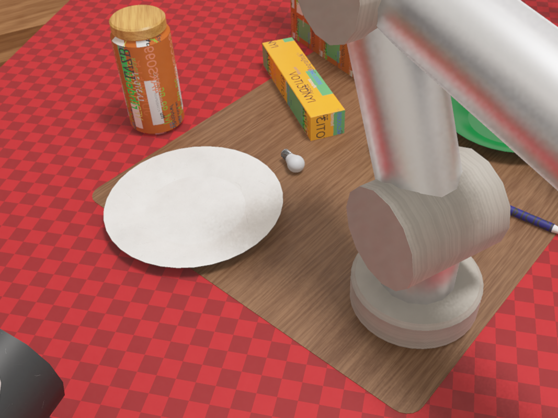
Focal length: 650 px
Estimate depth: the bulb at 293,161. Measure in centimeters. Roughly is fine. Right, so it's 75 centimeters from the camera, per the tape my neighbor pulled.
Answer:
75 centimeters.
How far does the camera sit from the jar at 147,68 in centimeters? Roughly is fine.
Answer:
76 centimeters.
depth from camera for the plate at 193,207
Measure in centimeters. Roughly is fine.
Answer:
72 centimeters.
